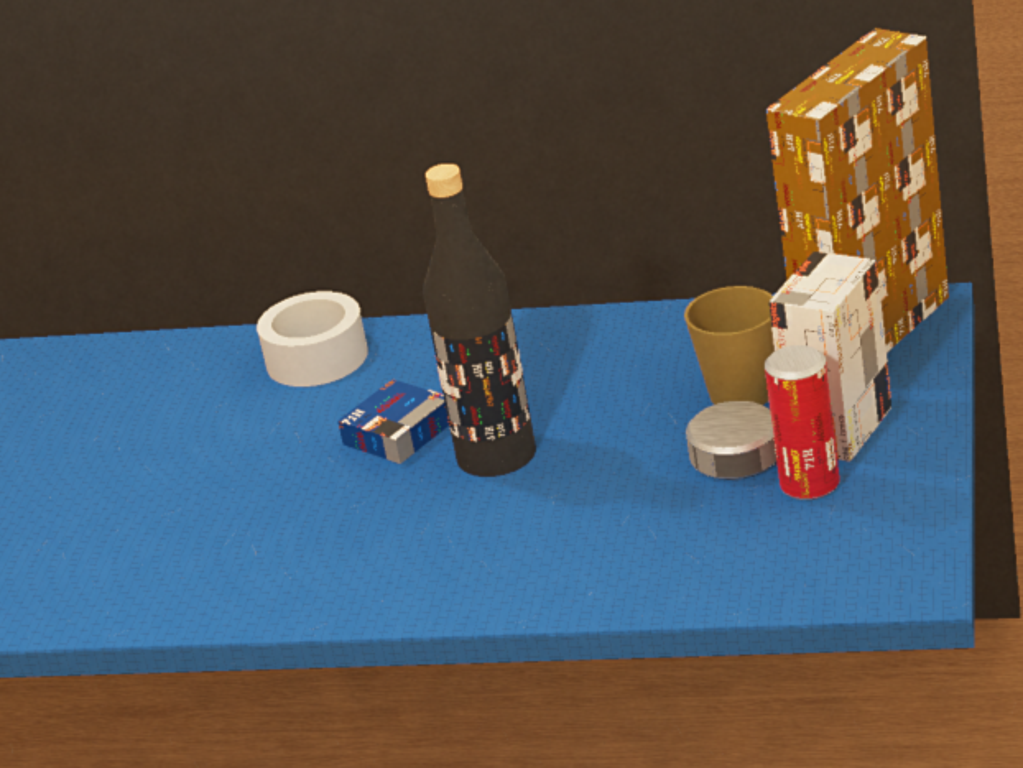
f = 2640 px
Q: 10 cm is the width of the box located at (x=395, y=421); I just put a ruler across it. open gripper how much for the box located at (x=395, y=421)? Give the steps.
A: Actual size: about 10.0 cm, as given
So the width is 10.0 cm.
